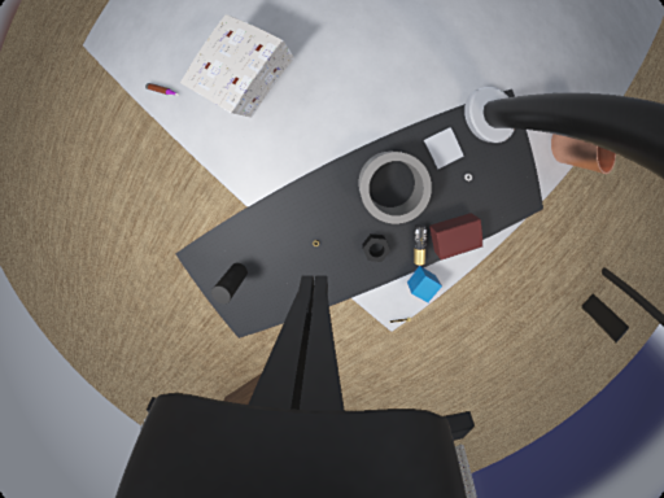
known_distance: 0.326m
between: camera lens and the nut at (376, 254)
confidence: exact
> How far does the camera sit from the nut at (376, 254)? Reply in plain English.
Along the camera's viewing axis, the nut at (376, 254) is 0.326m out.
